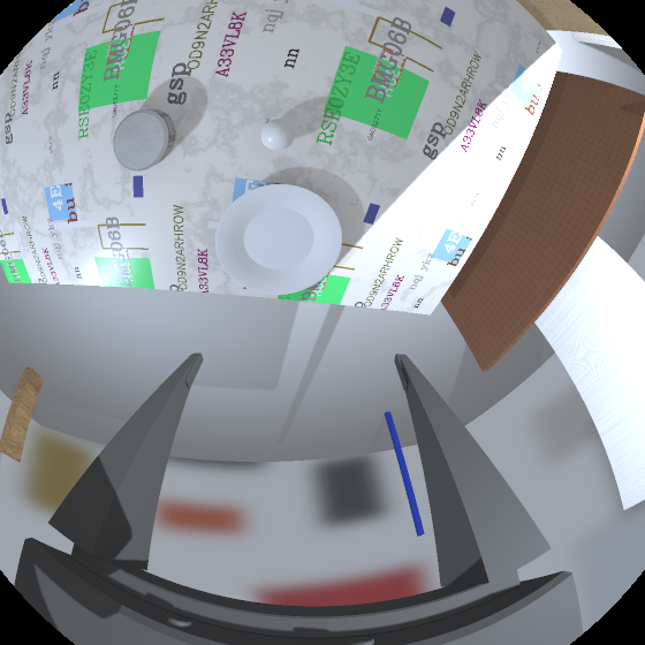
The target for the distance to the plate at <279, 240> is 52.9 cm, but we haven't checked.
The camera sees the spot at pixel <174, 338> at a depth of 138.7 cm.
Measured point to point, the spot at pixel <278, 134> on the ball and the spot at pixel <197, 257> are 23.9 cm apart.
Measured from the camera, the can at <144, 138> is 19.6 cm away.
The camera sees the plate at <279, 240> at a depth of 37.9 cm.
